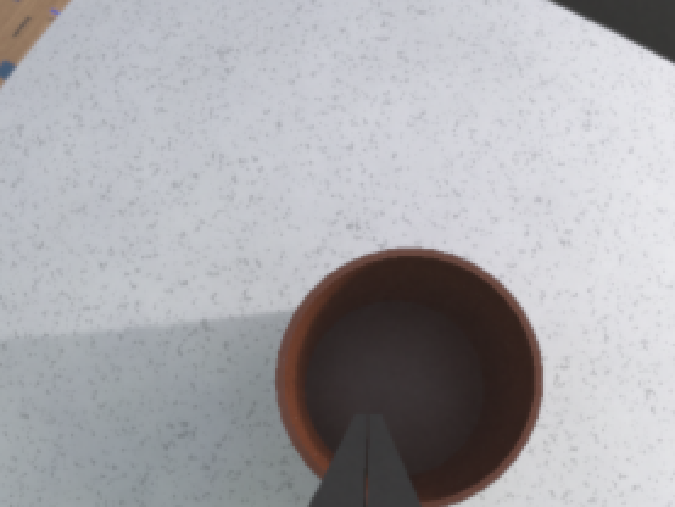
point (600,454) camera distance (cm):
24.9
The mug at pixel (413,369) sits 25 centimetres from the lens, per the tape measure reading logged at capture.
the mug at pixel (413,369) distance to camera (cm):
25
